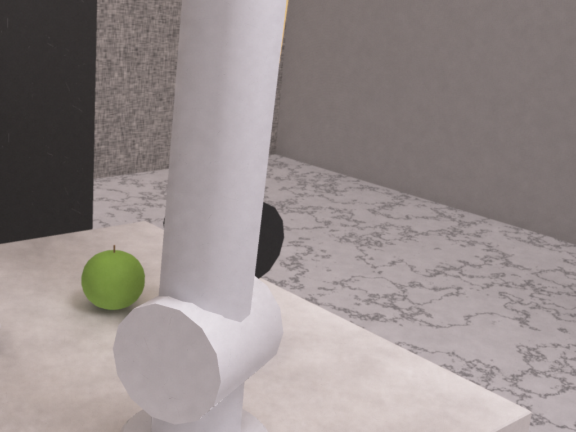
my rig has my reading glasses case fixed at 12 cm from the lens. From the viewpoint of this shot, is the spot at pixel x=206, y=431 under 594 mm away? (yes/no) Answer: no
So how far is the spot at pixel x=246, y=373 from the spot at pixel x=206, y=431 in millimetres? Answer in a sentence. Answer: The vector from the spot at pixel x=246, y=373 to the spot at pixel x=206, y=431 has a length of 62 mm.
